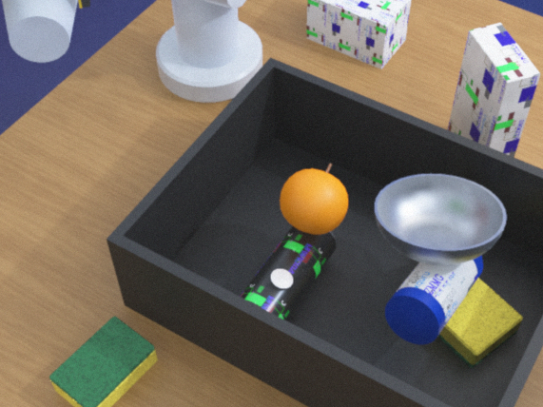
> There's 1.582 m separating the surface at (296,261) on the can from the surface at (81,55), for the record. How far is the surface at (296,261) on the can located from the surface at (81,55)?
1.582 m
